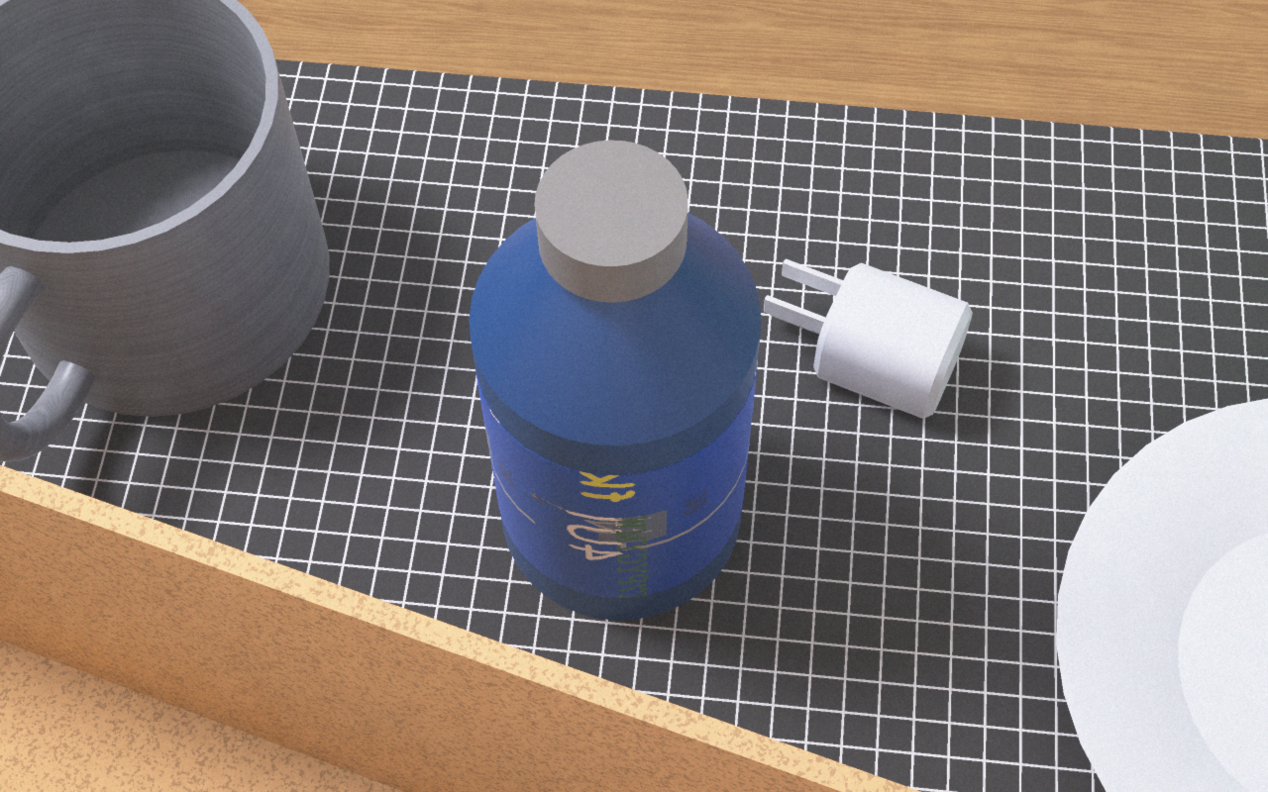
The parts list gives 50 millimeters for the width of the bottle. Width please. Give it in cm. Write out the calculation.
Real size = 5.0 cm (your figure)
So the width is 5.0 cm.
